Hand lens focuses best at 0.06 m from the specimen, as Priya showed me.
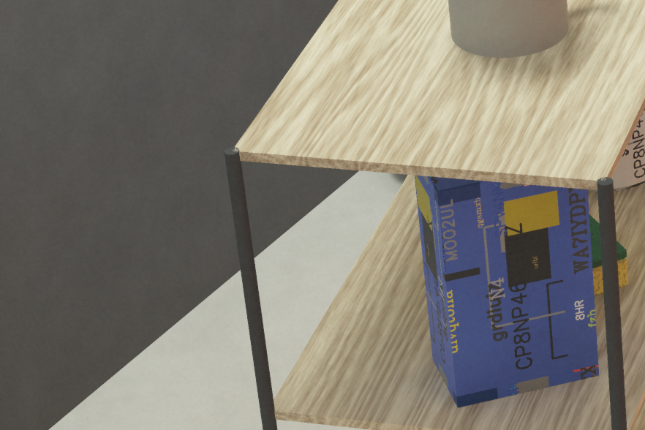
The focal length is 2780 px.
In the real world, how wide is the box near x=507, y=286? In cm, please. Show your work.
Distance ≈ 173.7 cm
Edges: (426, 292), (592, 276)
Apparent size = √((592 − 426)² + (292 − 276)²) = 167 px
Actual size = distance × apparent size ÷ focal length = 173.7 × 167 ÷ 2780 = 10.4 cm
